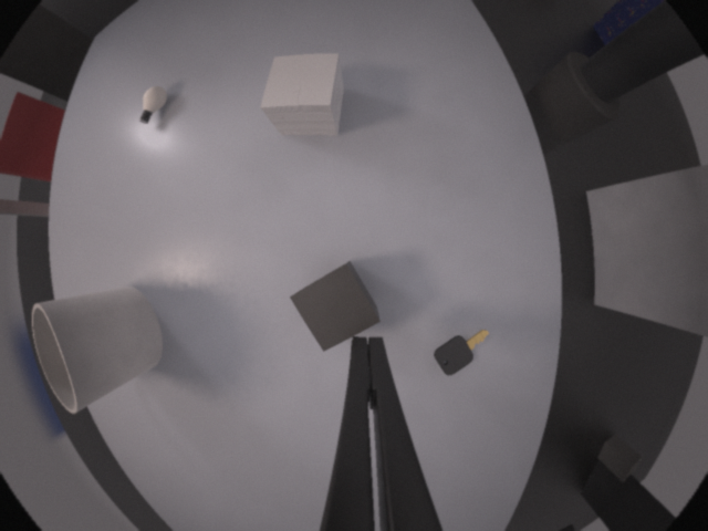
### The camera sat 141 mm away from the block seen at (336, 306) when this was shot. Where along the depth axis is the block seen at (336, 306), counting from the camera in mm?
141 mm

